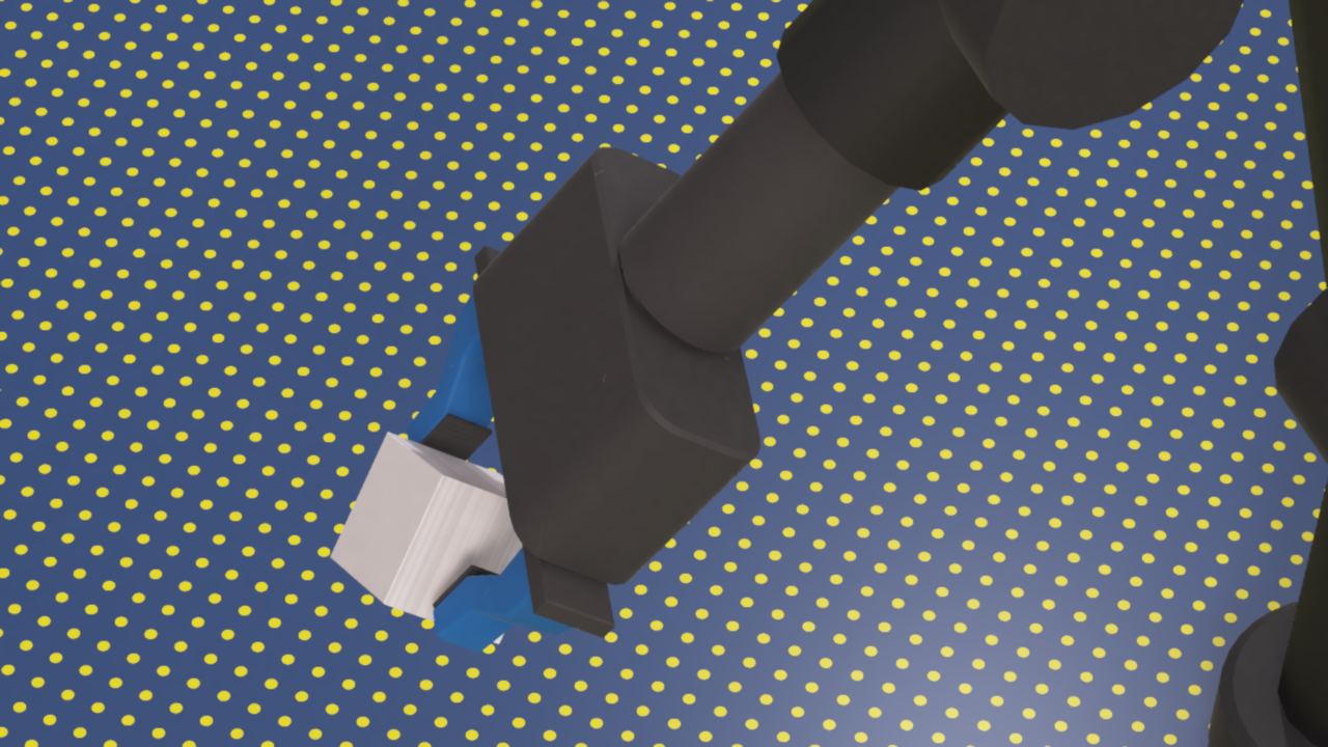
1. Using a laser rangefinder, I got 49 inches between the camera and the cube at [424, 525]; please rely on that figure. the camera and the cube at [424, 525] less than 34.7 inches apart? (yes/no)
no
